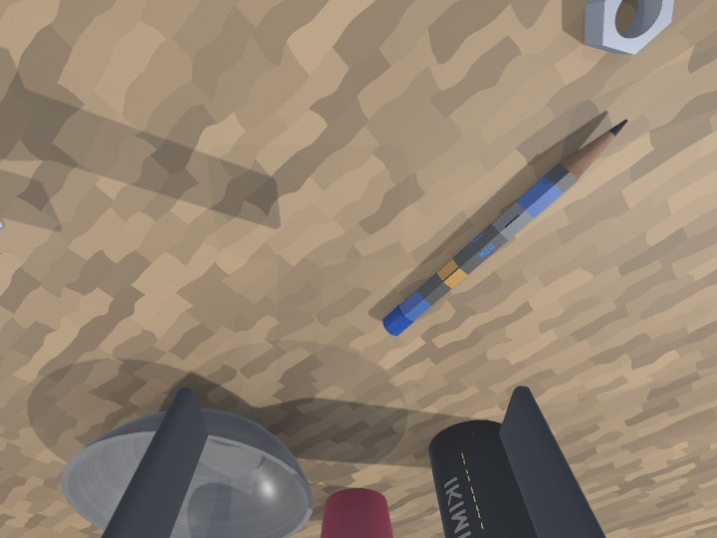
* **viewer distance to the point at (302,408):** 21.2 centimetres
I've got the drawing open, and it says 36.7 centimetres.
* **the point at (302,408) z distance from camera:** 36.7 centimetres
